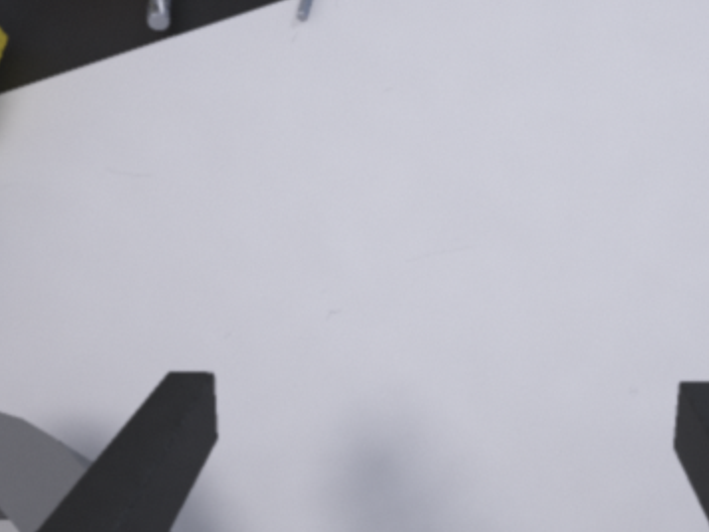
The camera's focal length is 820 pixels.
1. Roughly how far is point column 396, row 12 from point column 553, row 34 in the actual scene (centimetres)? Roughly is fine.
5
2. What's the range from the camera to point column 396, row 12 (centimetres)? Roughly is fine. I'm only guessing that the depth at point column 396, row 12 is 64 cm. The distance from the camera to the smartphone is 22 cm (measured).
21
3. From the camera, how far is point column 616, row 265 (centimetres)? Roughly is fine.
15
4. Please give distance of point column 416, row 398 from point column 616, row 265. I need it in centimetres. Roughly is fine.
4
